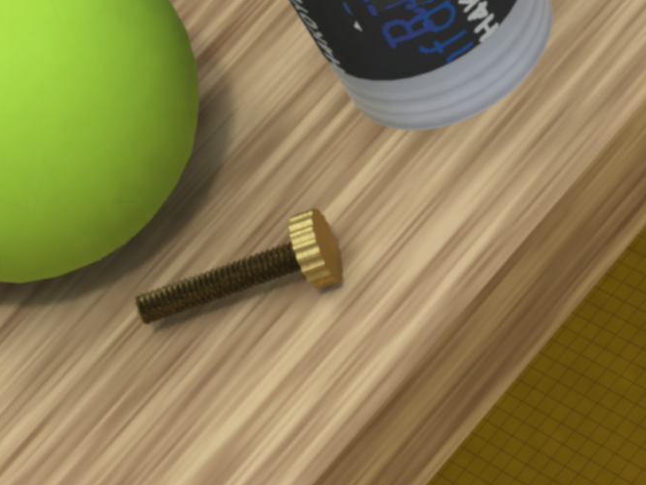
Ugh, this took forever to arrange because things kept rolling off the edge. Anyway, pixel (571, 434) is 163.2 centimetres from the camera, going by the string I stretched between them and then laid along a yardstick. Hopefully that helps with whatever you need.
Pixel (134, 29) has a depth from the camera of 53 centimetres.
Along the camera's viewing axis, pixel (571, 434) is 163.2 centimetres out.
